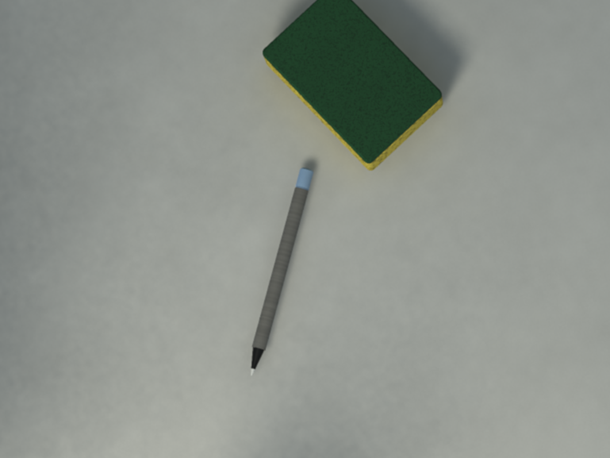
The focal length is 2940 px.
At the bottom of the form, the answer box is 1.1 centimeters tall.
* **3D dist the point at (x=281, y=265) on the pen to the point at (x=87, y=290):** 12 centimeters
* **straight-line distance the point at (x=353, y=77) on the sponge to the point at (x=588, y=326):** 20 centimeters
